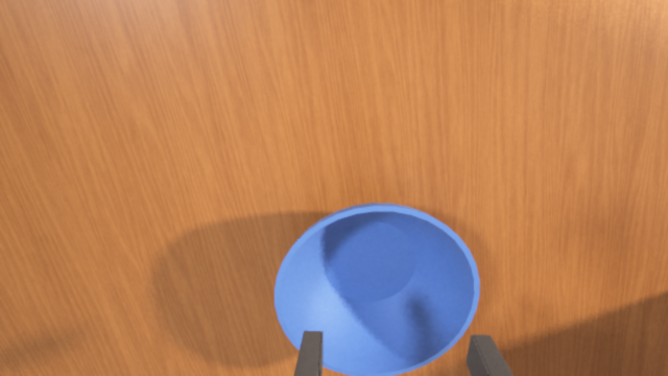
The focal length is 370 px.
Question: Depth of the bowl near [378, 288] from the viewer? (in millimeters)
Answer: 250 mm

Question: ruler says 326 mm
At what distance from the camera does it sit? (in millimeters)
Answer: 326 mm

